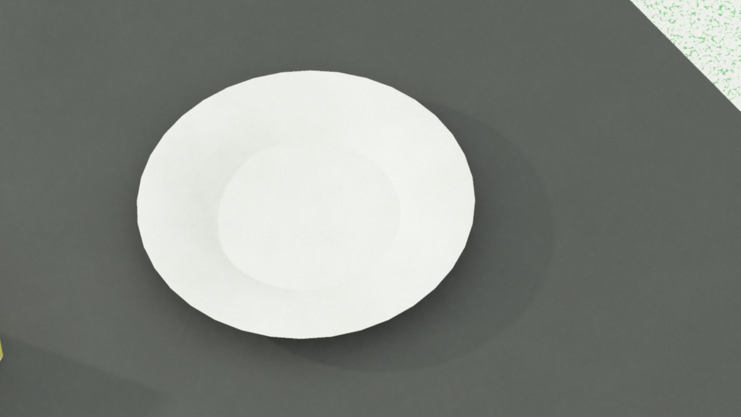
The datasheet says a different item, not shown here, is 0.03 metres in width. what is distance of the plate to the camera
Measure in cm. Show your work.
Actual size ≈ 15.1 cm
Endpoints: (137, 216), (474, 192)
Apparent size = √((474 − 137)² + (216 − 192)²) = 338 px
Focal length ≈ 3270 px
Distance from the camera = focal length × actual size / apparent size = 3270 × 15.1 / 338 = 146.1 cm
